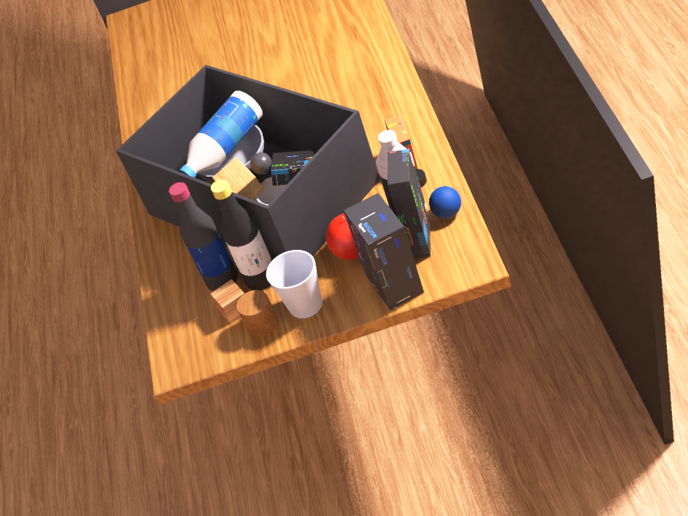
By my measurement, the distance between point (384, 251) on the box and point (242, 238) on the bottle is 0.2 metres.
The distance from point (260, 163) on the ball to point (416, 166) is 0.23 metres.
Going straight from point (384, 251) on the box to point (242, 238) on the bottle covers 0.2 metres.
